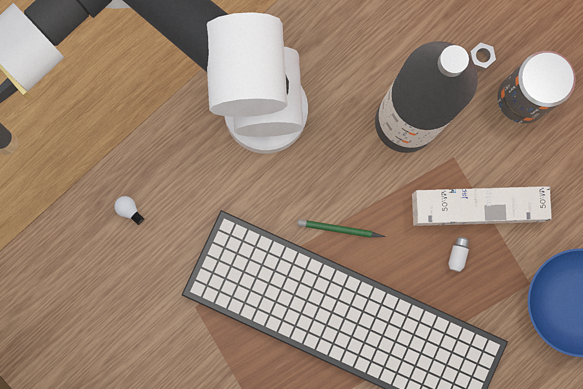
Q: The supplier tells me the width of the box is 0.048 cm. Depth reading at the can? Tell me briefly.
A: Around 1.158 m.
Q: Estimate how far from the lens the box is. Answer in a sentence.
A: Its depth is about 1.219 m.
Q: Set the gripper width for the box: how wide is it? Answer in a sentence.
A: 0.048 cm can't be right. It looks like about 0.048 m.
